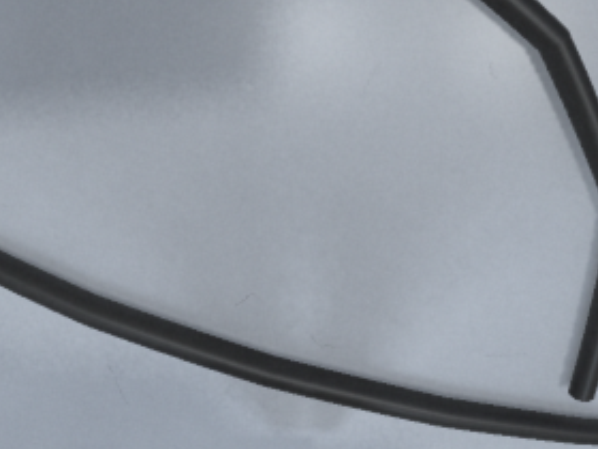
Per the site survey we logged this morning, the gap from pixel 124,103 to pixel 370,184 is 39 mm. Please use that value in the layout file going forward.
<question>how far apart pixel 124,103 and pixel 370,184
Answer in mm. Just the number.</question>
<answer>39</answer>
